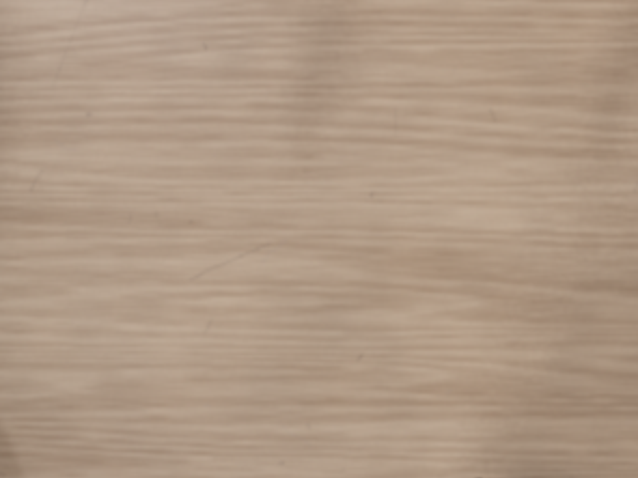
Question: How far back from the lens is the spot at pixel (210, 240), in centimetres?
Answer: about 18.1 cm

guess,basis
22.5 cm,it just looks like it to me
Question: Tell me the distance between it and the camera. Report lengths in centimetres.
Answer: about 18.1 cm

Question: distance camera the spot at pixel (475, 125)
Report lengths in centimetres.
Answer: about 16.5 cm

